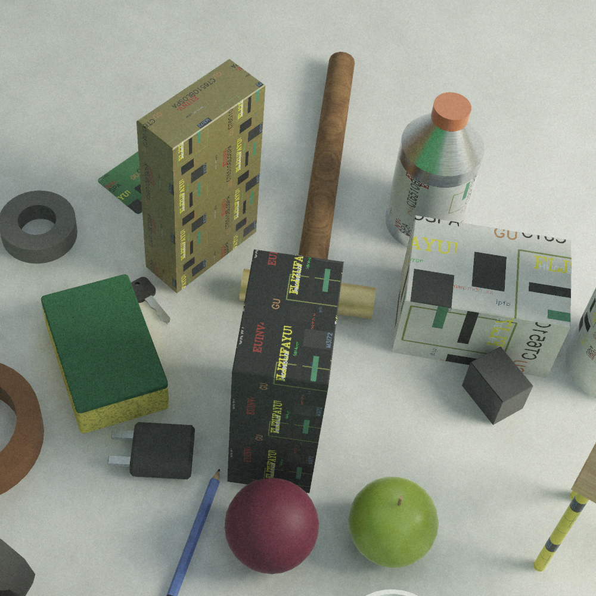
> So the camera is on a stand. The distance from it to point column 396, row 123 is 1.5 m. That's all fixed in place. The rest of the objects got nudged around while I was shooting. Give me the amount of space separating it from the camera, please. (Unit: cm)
150 cm
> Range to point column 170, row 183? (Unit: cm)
Roughly 117.2 cm
